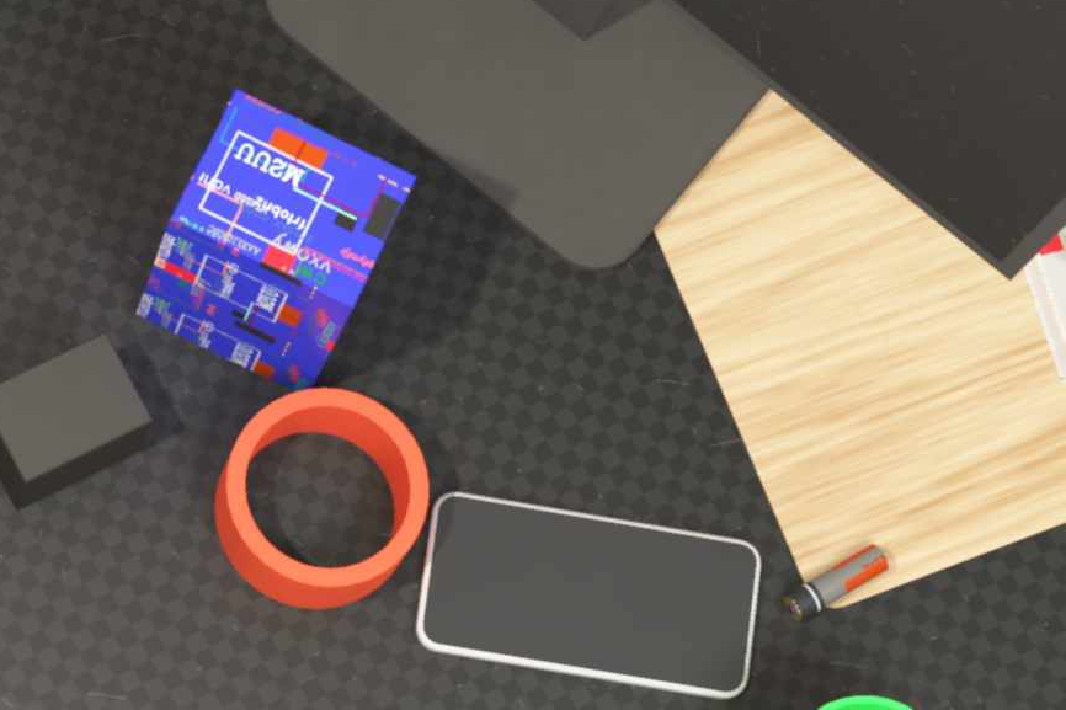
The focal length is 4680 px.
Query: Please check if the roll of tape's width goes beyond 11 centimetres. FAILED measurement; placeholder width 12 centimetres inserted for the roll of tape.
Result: no
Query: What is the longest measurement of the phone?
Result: approx. 16 centimetres
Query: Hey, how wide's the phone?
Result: approx. 8 centimetres
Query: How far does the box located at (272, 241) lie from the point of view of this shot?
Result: approx. 204 centimetres
